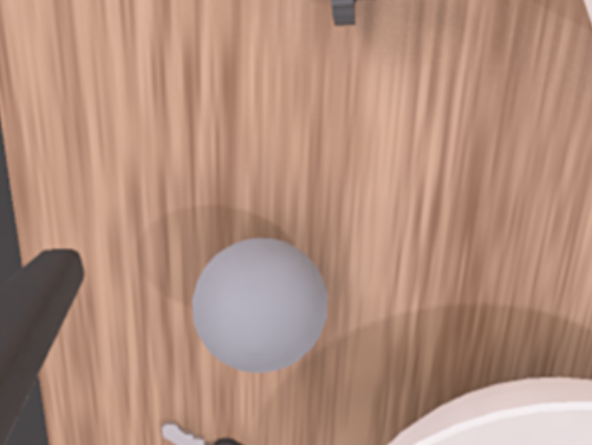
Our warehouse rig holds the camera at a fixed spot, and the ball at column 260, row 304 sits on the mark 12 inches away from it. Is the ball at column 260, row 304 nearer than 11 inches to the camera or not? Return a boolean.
false
